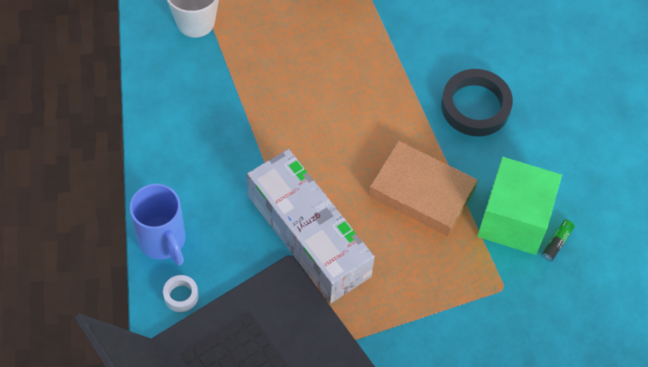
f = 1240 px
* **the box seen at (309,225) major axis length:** 0.7 ft
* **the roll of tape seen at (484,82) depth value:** 6.2 ft
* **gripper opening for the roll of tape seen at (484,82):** 0.3 ft
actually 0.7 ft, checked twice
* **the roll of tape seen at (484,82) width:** 0.7 ft
